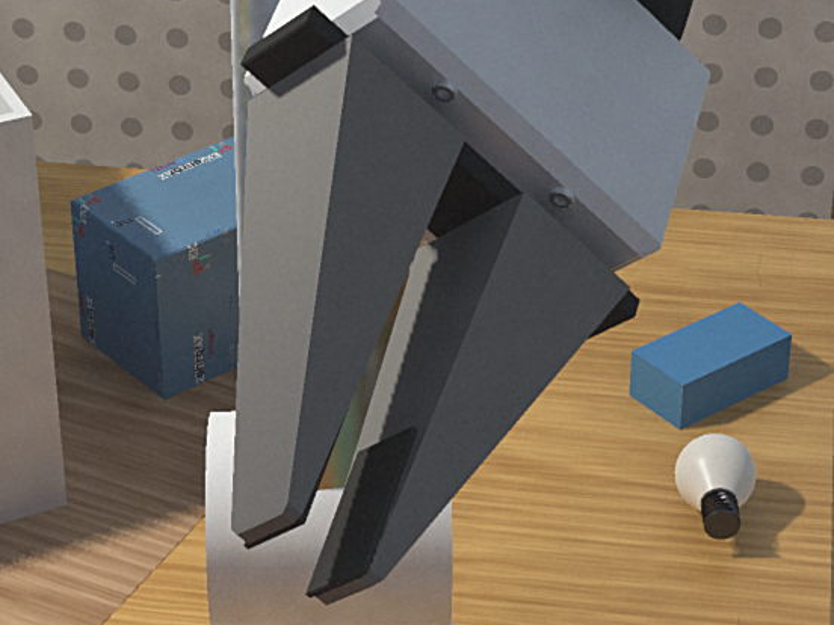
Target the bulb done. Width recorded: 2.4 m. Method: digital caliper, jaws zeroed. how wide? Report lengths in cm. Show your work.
2.4 m can't be right, so I'll go by the picture.
Distance from the camera ≈ 96.4 cm
Opposite edges: (689, 504), (753, 462)
Apparent size = √((753 - 689)² + (504 - 462)²) = 77 px
Focal length ≈ 2580 px
Physical size = distance from the camera × apparent size / focal length = 96.4 × 77 / 2580 = 2.9 cm
